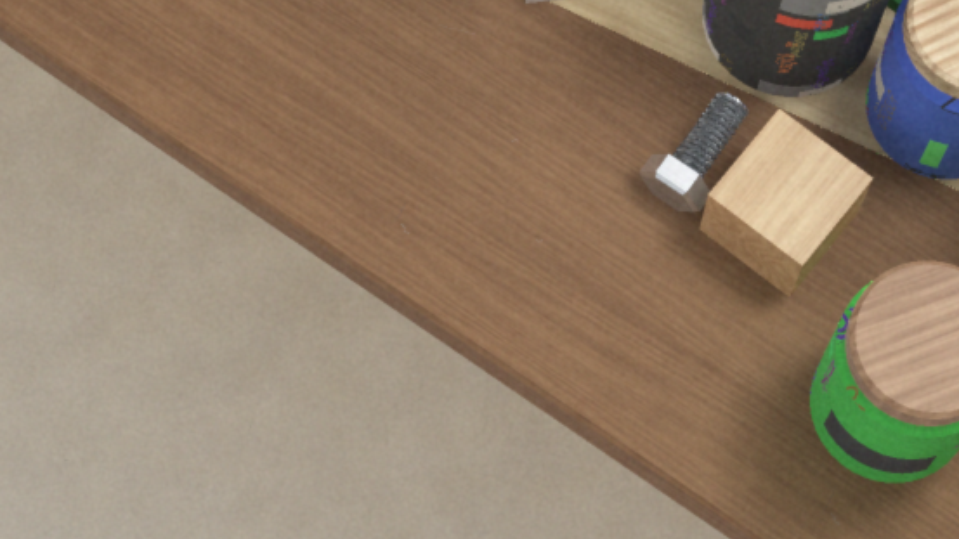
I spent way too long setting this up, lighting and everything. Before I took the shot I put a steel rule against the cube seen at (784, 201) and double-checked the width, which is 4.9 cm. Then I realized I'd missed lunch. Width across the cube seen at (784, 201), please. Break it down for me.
True size = 4.9 cm (your figure)
Answer: 4.9 cm
